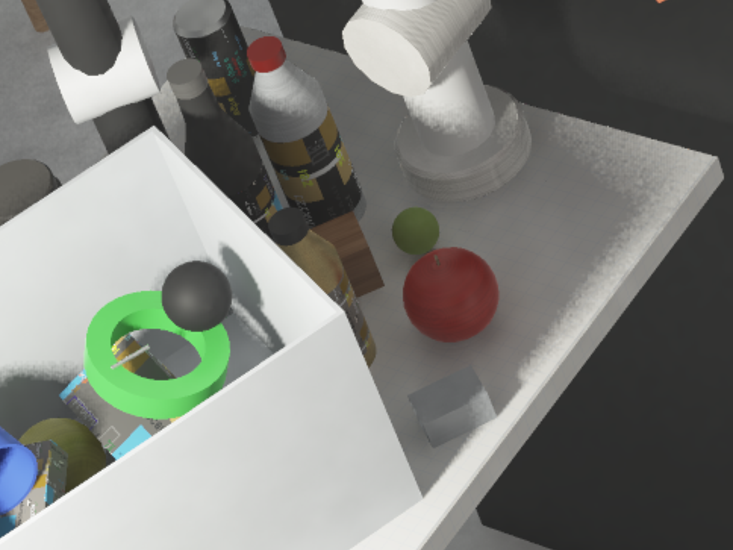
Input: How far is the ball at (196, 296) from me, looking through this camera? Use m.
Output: Estimated at 3.2 meters.
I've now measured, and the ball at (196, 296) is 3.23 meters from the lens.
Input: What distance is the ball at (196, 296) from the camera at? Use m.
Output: 3.23 meters from the camera.
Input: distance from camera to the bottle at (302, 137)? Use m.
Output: That's 3.39 meters.
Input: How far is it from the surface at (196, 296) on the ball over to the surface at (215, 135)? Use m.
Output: Straight line: 0.17 meters.
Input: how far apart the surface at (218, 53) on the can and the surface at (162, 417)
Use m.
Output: I get 0.42 meters.
